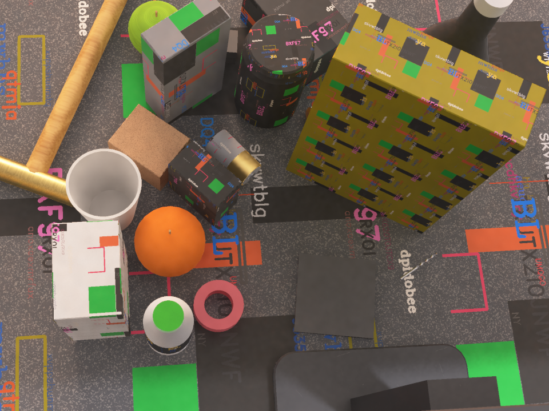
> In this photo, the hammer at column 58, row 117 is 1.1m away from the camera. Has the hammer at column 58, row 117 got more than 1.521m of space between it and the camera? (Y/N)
N
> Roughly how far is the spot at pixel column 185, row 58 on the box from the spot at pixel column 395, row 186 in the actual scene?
About 0.321m
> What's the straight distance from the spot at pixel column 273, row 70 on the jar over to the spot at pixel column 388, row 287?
About 0.355m
